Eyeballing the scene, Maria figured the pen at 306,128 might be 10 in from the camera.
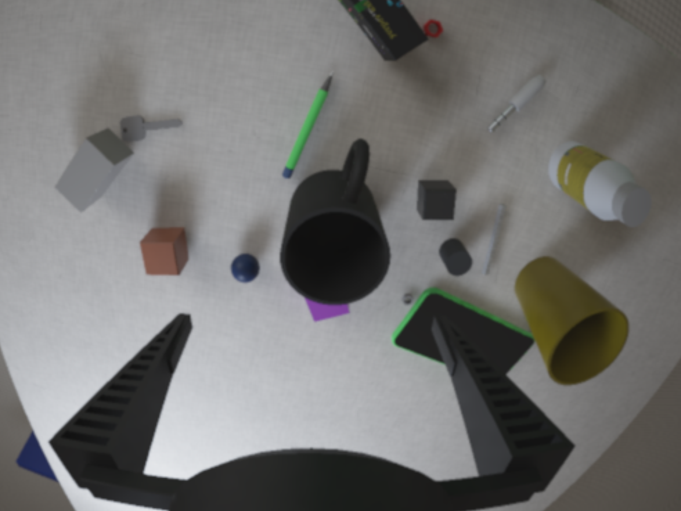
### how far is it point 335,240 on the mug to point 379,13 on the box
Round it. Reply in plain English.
~7 in

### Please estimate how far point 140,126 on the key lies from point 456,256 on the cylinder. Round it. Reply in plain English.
Estimated: 11 in.

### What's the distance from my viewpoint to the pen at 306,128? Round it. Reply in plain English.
About 12 in.

